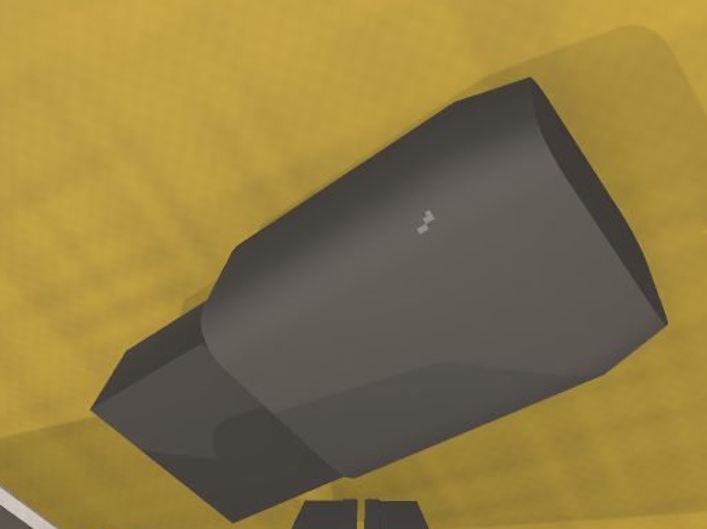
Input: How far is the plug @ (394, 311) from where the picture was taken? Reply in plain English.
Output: Looks like 5.2 cm.
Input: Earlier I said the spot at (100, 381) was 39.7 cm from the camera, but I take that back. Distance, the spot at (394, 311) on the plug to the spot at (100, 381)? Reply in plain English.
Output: approx 4.8 cm
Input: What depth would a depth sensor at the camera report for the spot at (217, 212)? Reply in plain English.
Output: 6.9 cm.
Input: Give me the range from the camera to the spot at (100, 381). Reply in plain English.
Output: I'd say 8.5 cm.
